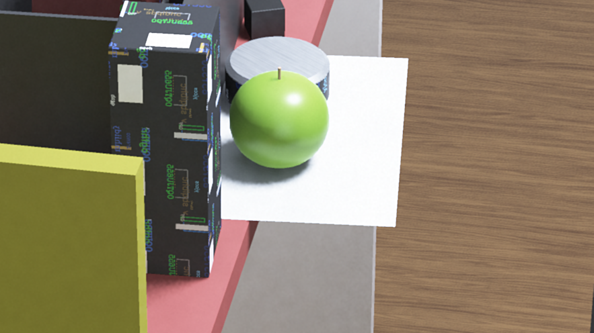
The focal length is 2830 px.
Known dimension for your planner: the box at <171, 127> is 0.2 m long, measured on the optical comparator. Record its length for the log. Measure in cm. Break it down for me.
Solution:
Physical size = 20.0 cm (given)
Answer: 20.0 cm
